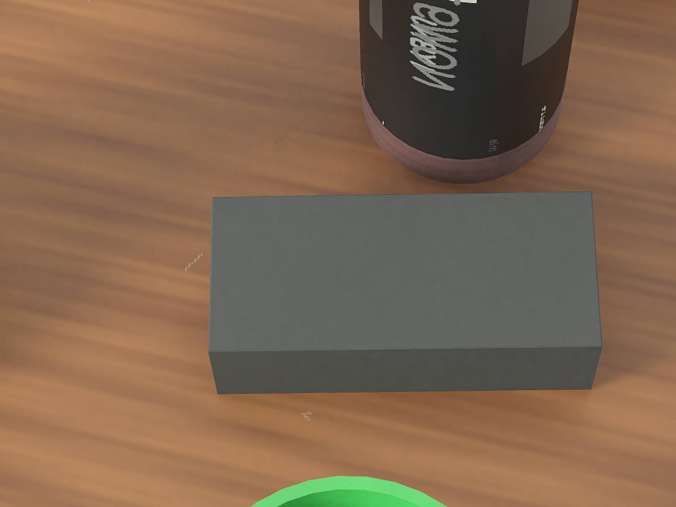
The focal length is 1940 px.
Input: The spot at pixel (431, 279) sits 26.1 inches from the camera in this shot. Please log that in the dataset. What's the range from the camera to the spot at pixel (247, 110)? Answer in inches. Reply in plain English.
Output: It's 29.1 inches away.
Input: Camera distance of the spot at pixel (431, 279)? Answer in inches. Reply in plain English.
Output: Depth: 26.1 inches.
